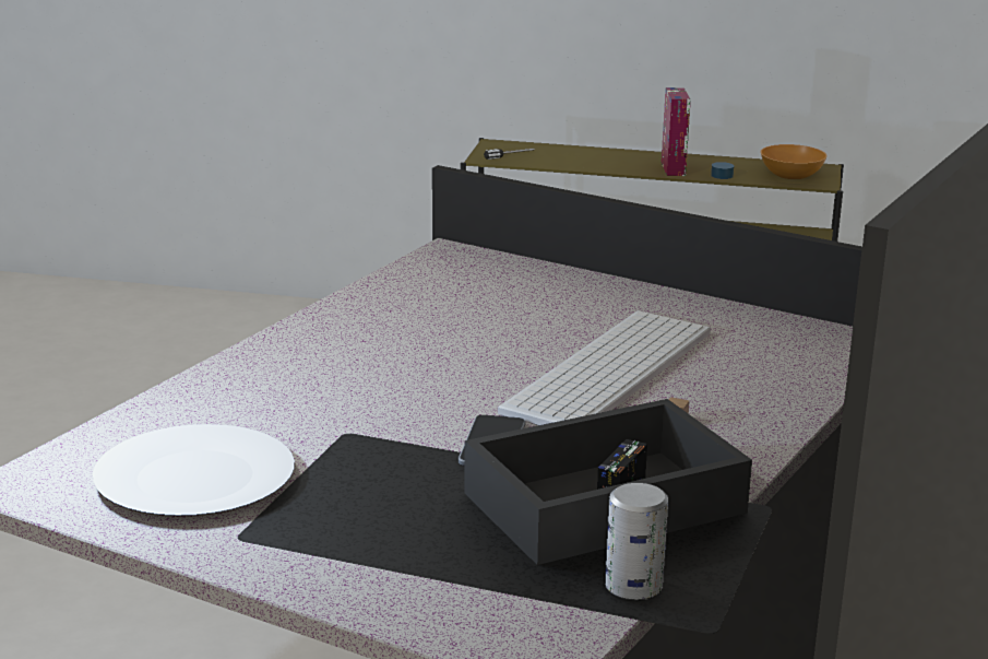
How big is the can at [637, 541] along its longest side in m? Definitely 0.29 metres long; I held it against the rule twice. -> 0.29 metres
